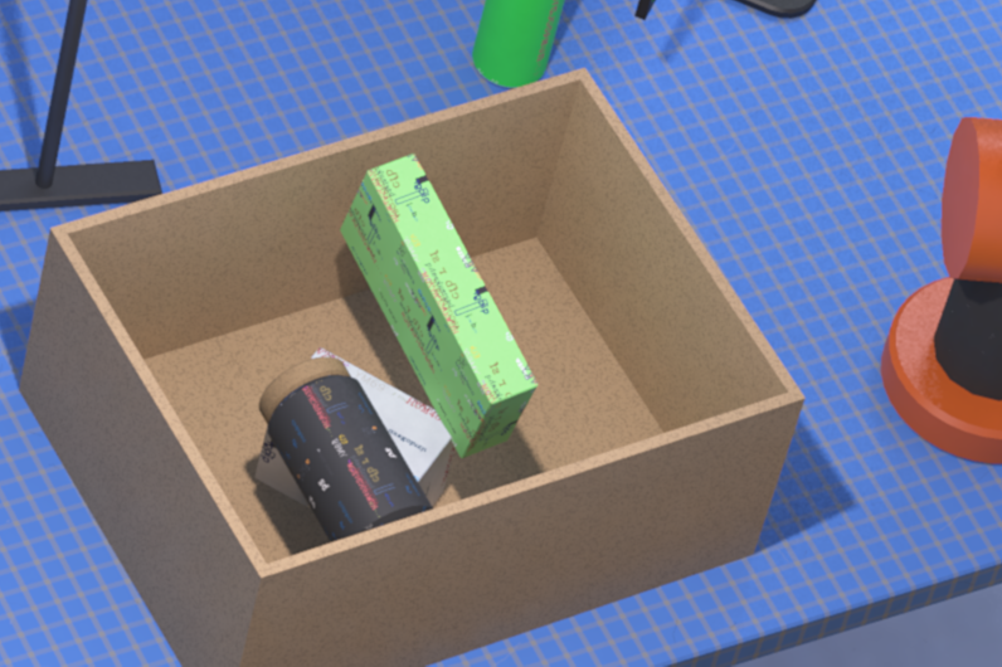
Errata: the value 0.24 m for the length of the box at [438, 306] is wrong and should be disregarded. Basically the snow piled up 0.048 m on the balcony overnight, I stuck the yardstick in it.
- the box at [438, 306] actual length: 0.2 m
